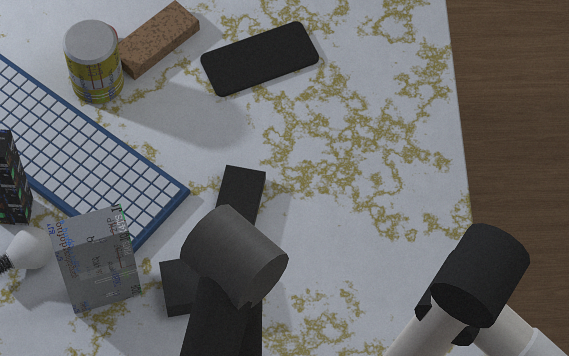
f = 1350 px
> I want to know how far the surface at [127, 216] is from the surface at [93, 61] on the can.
about 21 centimeters
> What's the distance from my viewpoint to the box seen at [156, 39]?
about 194 centimeters
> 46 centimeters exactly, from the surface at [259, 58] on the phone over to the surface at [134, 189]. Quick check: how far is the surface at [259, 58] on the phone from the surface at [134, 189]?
46 centimeters
